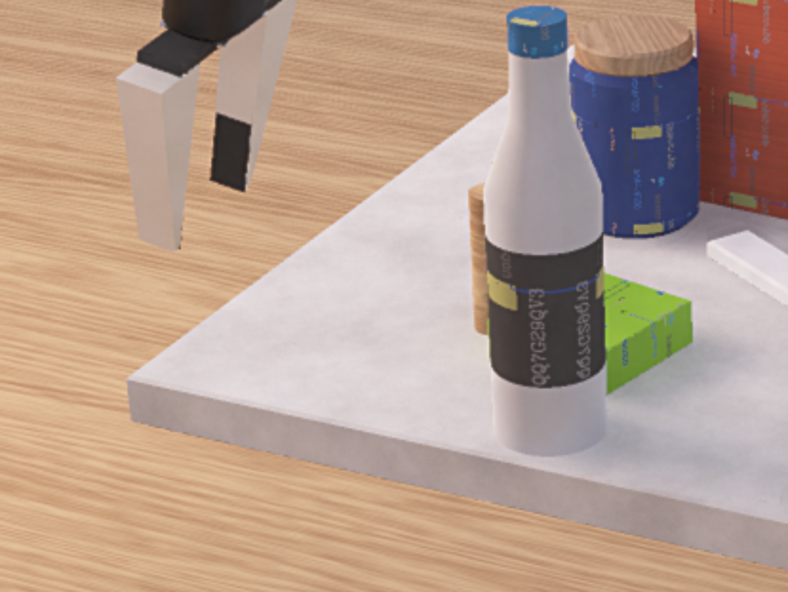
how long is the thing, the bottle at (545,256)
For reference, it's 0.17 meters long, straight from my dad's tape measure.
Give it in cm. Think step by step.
Physical span = 17.0 cm (given)
So the length is 17.0 cm.
